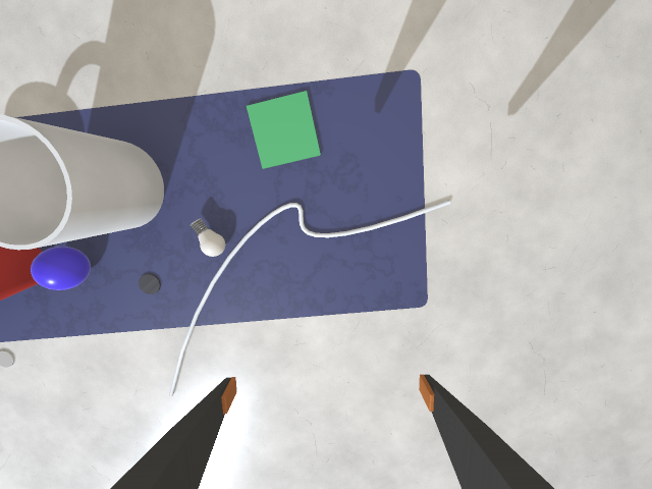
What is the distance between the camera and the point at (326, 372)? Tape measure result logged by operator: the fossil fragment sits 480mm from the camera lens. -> Approximately 294mm.
